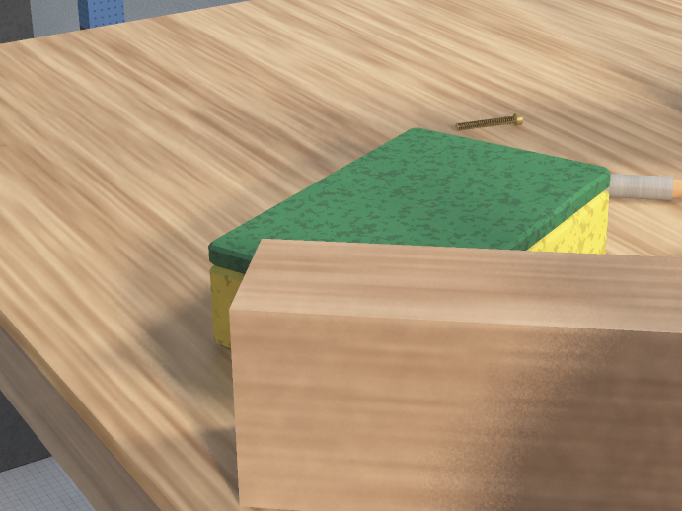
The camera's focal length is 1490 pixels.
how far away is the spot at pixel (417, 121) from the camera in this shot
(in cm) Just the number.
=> 56.4
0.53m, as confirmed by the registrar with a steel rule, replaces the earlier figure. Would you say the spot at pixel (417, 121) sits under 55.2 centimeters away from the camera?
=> yep
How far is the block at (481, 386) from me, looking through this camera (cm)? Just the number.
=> 29.6
